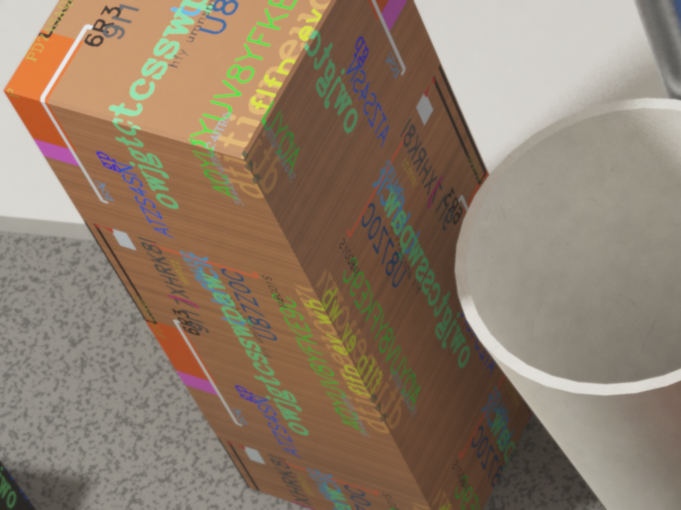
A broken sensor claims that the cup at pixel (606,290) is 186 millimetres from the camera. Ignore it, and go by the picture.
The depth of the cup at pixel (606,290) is 901 millimetres.
